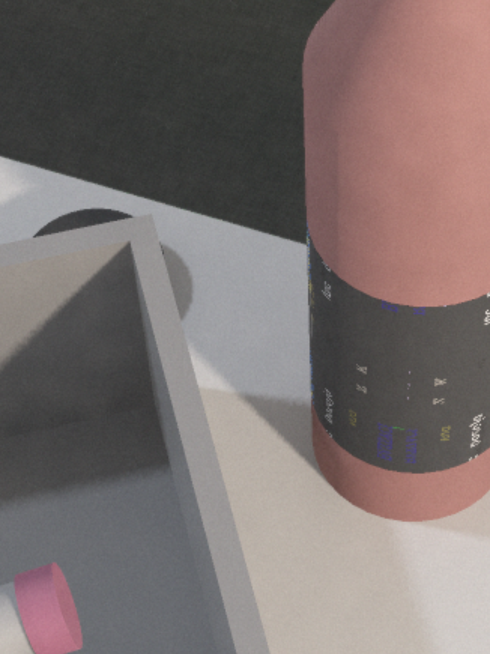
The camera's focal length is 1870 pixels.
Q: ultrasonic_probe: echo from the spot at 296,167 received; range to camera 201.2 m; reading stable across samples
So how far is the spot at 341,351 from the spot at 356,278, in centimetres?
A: 5.2 cm.
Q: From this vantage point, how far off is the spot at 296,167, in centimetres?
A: It looks closer to 201.2 cm, so I'd double-check that 201.2 m.
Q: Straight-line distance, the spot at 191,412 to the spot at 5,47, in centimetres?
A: 149.5 cm.
